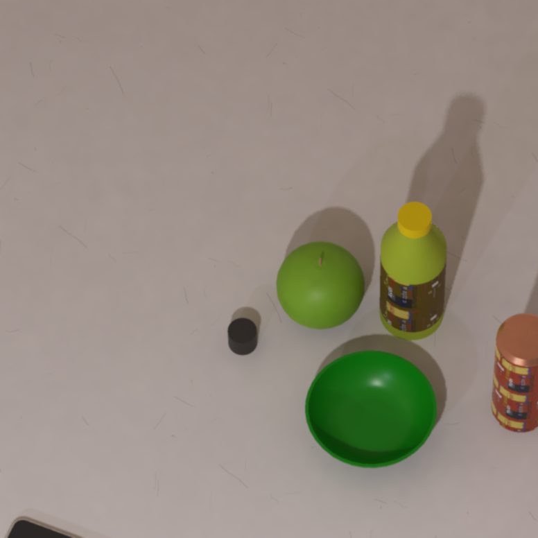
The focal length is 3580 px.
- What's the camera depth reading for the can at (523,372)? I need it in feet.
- 10.3 ft
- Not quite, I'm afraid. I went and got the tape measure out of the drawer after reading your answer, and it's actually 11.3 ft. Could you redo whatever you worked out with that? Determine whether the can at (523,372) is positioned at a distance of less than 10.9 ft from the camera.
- no
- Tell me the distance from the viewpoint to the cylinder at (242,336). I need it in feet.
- 11.7 ft
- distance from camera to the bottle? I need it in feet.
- 11.5 ft
